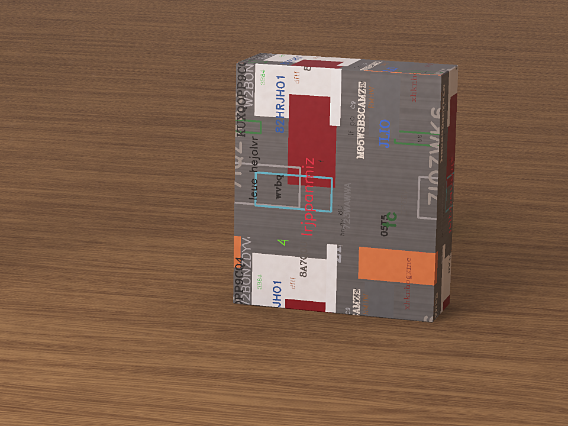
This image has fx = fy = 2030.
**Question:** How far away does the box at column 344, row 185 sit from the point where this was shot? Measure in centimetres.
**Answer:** 158

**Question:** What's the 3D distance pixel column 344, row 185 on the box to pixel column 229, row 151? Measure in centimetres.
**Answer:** 70

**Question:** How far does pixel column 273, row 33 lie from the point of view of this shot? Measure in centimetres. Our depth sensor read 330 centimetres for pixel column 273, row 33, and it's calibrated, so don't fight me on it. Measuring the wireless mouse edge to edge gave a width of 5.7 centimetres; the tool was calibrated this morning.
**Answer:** 330

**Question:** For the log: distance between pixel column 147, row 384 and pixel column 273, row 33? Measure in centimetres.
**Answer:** 193

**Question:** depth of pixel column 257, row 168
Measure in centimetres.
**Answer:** 161

